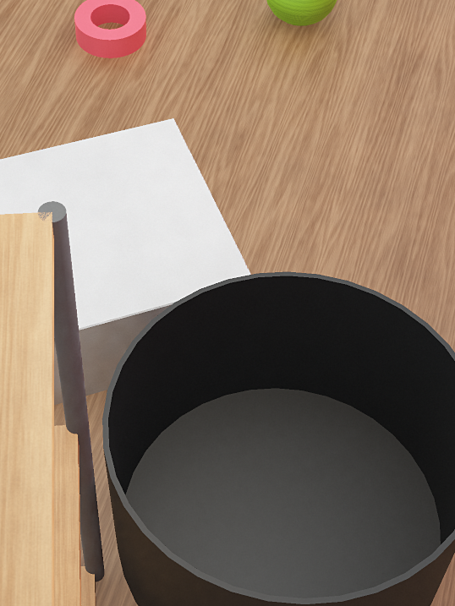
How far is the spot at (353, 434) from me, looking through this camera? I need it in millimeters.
754 millimeters
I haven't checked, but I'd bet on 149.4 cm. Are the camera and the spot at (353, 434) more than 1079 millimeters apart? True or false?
false
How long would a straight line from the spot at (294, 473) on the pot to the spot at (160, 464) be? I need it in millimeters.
82 millimeters
